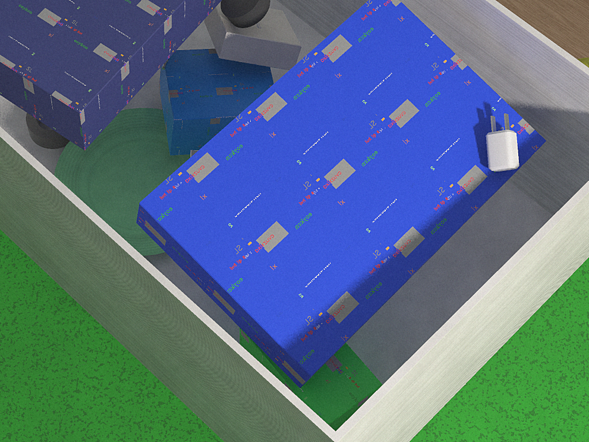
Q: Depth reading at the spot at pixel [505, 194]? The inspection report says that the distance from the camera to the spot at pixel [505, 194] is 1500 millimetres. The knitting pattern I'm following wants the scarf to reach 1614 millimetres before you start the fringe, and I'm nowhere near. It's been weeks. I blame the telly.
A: According to the information above, 1500 millimetres.
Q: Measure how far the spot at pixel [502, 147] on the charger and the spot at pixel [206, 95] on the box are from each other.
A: It comes to 349 millimetres.
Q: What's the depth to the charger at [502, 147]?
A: It's 1292 millimetres away.
